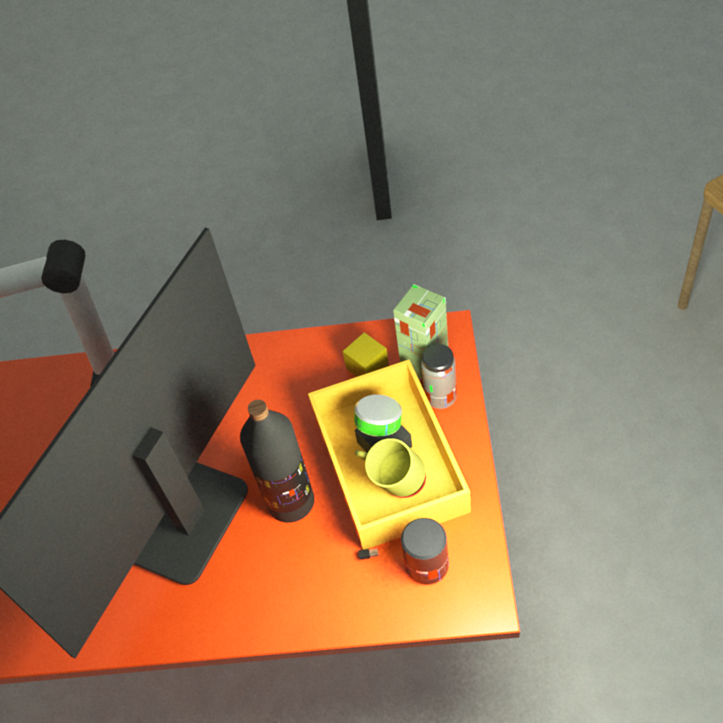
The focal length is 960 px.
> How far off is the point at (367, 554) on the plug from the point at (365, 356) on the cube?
39 centimetres.
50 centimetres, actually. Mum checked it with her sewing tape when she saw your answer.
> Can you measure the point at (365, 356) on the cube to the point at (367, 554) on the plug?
50 centimetres.
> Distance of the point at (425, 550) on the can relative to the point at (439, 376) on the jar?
43 centimetres.
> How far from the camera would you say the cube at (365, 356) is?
236 centimetres.
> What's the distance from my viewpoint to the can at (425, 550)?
197 centimetres.
